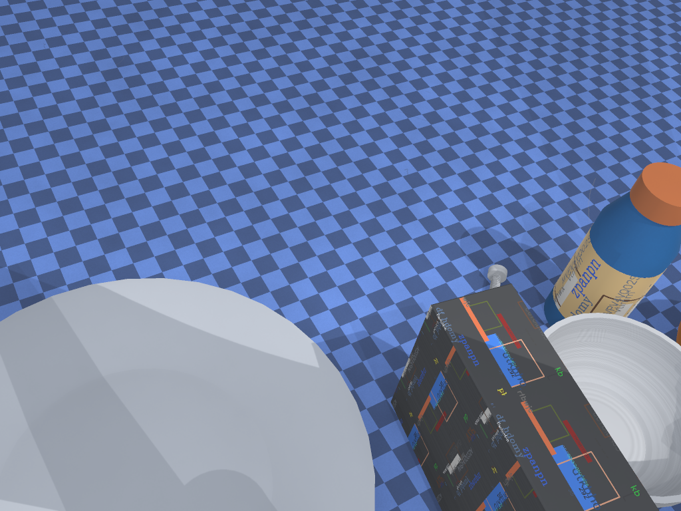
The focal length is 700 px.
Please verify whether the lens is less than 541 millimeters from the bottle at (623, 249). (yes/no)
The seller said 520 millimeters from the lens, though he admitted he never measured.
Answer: Yes
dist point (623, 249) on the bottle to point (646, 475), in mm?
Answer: 114
